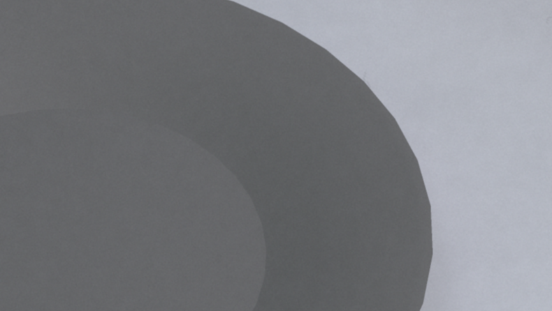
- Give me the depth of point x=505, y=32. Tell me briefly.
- Roughly 48 cm from the viewpoint.
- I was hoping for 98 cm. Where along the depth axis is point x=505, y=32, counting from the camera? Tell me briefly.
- Roughly 48 cm from the viewpoint.
